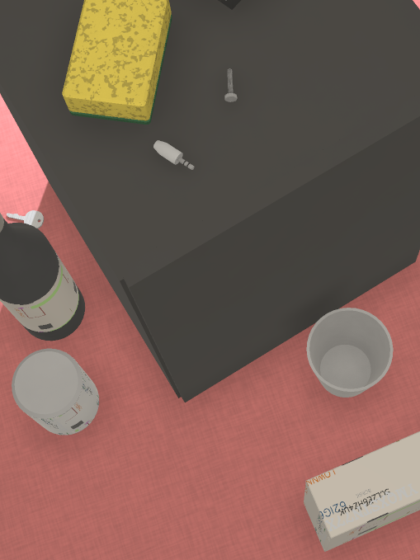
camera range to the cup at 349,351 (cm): 121.2
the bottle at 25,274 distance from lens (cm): 105.3
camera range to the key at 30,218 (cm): 129
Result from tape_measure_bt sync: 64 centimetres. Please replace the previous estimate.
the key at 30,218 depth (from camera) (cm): 64
